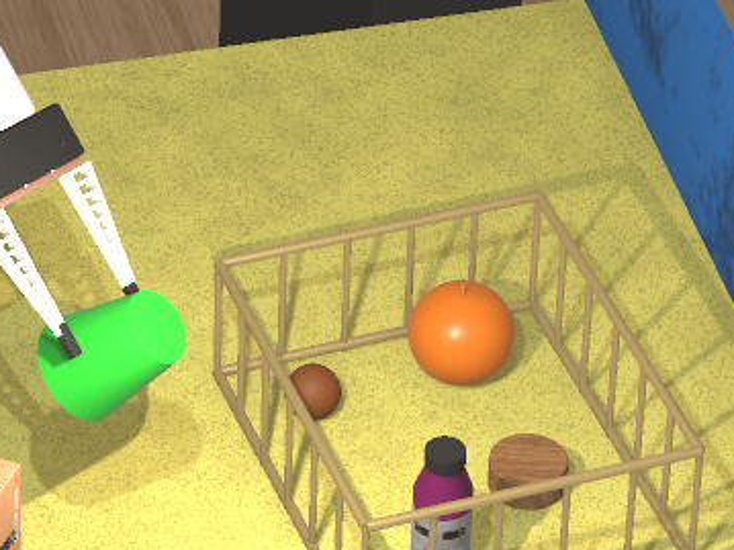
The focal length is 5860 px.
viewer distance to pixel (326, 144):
4.67 meters
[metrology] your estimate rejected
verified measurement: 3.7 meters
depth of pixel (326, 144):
3.7 meters
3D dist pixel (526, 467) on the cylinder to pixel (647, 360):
0.1 meters
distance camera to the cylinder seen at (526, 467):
3.43 meters
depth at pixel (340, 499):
3.32 meters
